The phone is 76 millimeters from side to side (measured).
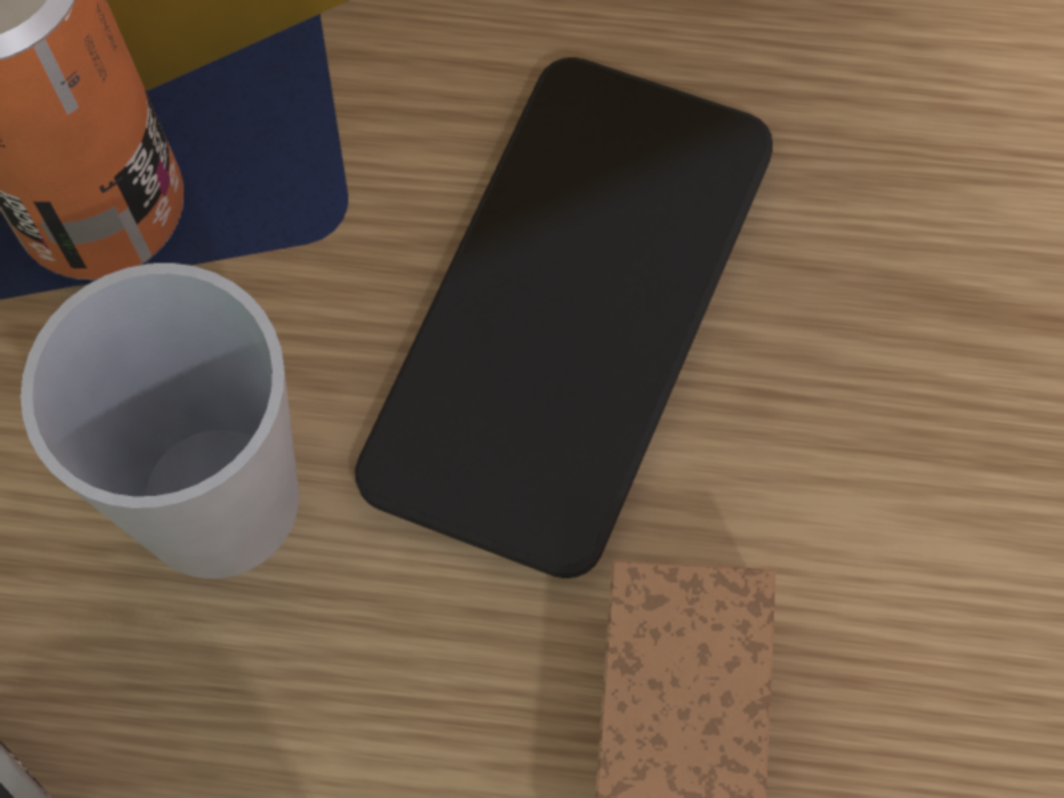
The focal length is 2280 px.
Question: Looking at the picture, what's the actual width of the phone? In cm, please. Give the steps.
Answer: Actual size ≈ 7.6 cm (your figure)
No estimate is needed, so the answer is 7.6 cm.
